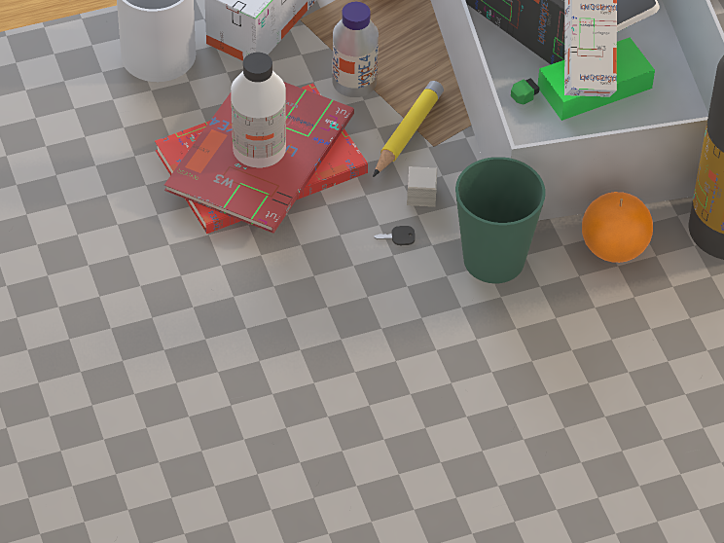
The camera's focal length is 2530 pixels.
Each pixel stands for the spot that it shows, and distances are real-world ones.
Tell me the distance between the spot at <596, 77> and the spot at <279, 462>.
0.53 metres.
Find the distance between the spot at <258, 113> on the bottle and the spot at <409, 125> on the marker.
0.2 metres.
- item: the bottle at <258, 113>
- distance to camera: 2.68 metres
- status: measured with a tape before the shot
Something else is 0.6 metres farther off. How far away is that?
3.28 metres.
